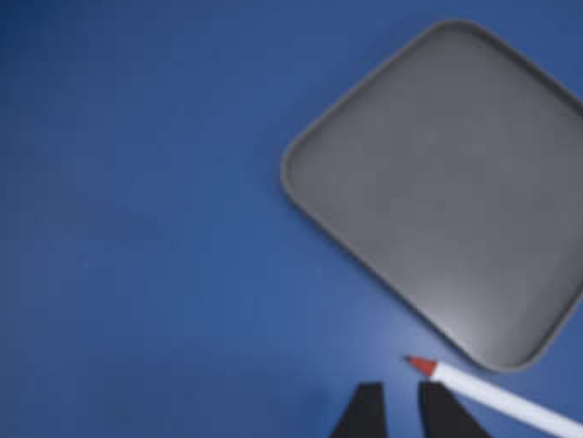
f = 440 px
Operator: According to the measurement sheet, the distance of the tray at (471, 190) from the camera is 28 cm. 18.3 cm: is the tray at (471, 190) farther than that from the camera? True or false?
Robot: True
